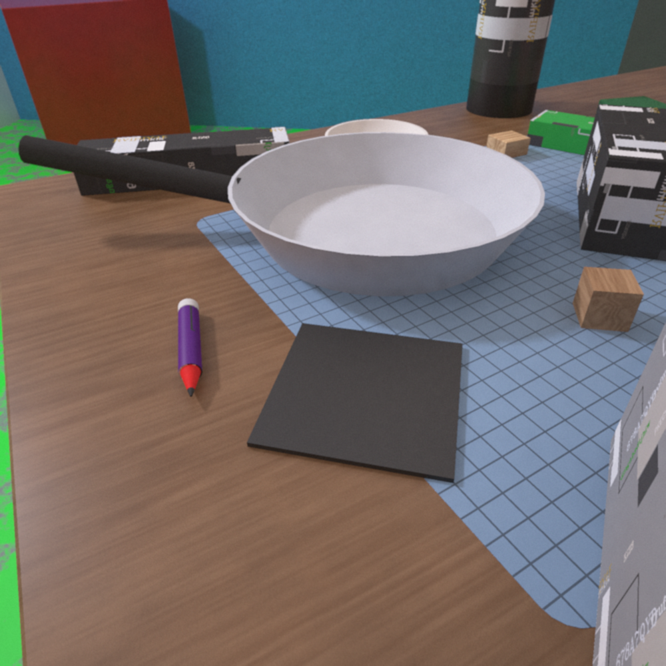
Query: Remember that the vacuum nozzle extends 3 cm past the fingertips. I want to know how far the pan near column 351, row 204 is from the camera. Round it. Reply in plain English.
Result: Estimated at 47 cm.
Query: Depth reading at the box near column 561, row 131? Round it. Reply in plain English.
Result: Approximately 57 cm.
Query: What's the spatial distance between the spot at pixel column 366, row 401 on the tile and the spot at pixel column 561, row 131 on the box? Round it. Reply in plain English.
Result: About 45 cm.
